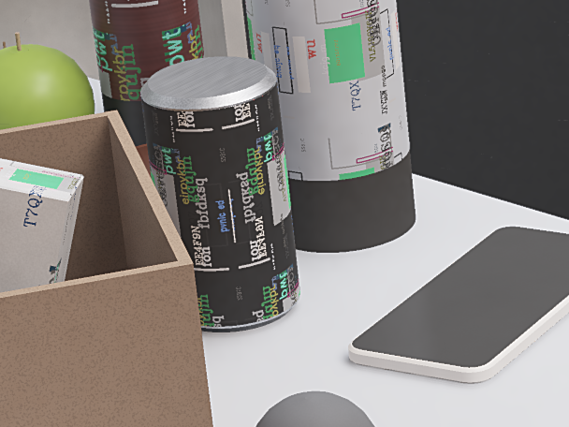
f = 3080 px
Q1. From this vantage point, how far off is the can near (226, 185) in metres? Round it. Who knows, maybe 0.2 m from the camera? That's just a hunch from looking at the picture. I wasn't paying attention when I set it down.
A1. 1.5

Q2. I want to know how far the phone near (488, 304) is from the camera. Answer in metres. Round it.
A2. 1.5

